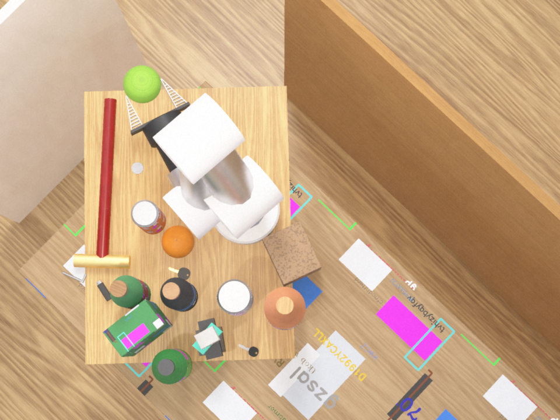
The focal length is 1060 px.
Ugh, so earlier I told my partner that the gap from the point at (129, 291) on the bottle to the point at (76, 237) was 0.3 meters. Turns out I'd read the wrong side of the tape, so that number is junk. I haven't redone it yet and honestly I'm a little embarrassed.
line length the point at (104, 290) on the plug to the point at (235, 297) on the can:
0.29 meters
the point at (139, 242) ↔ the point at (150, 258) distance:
0.04 meters
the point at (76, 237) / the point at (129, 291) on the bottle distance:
0.27 meters
